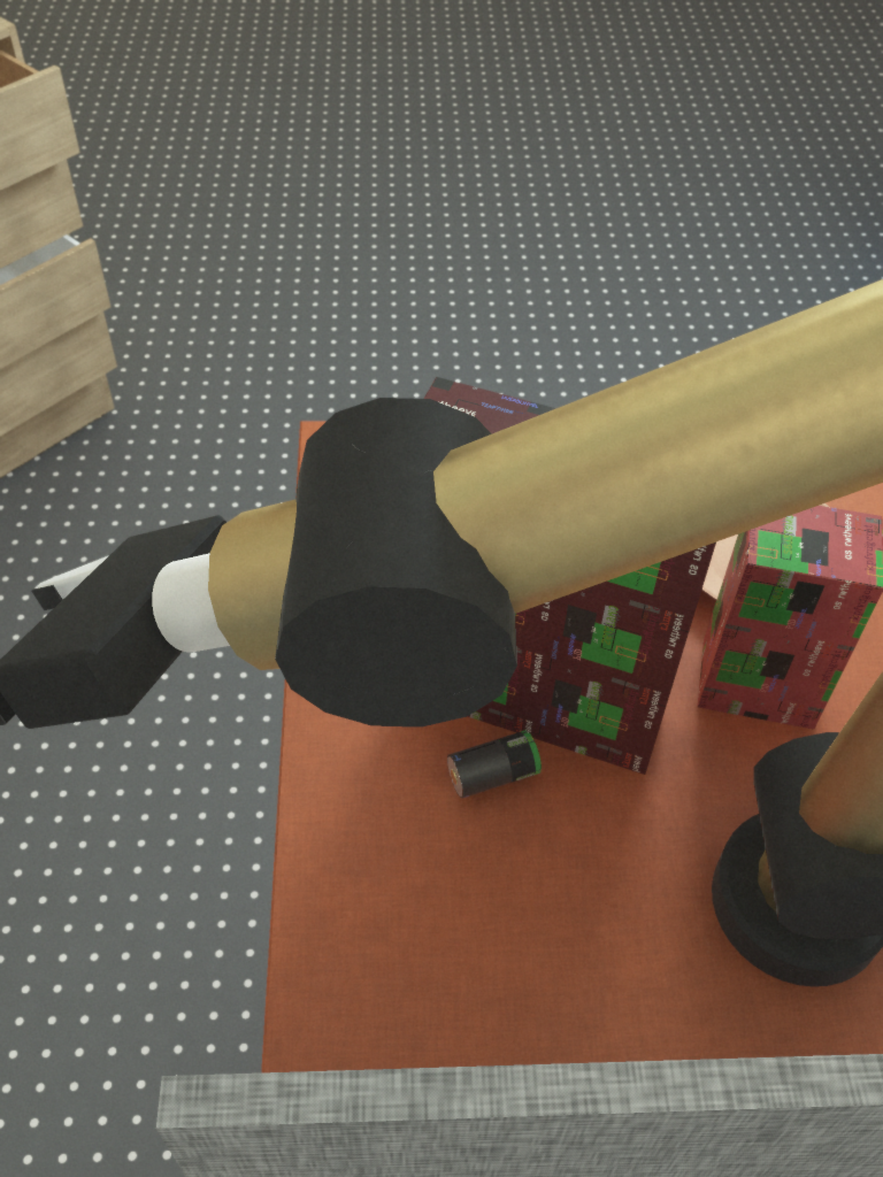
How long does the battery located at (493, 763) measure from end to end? 6.5 cm
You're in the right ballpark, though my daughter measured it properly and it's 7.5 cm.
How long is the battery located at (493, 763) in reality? 7.5 cm
